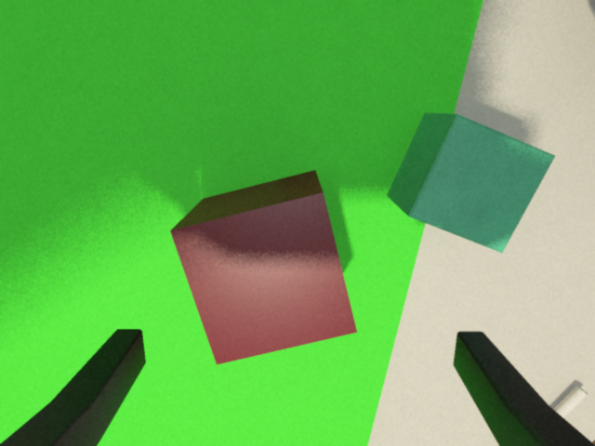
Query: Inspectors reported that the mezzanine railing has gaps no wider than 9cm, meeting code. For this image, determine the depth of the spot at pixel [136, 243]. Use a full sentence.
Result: Seen from the camera, the spot at pixel [136, 243] lies at a depth of 19.9cm.
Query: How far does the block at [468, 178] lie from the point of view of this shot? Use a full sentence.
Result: Measured from the camera, the block at [468, 178] is 15.3cm away.
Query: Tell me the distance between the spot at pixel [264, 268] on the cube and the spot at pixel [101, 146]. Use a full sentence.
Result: Going straight from the spot at pixel [264, 268] on the cube to the spot at pixel [101, 146] covers 9.8cm.
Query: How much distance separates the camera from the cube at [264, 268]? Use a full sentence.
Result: The cube at [264, 268] has a depth from the camera of 14.6cm.
